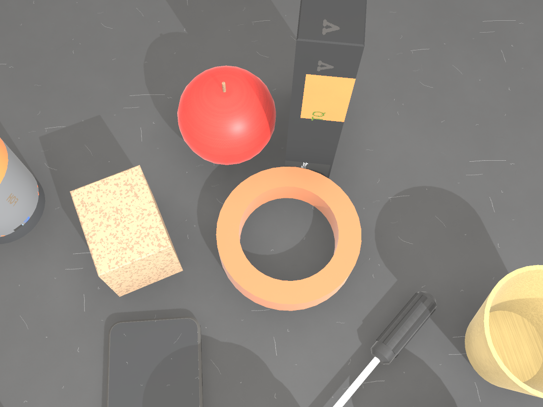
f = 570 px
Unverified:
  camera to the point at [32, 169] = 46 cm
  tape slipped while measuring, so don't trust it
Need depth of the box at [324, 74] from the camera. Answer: Maybe 33.9 cm.
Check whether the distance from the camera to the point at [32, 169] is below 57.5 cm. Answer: yes
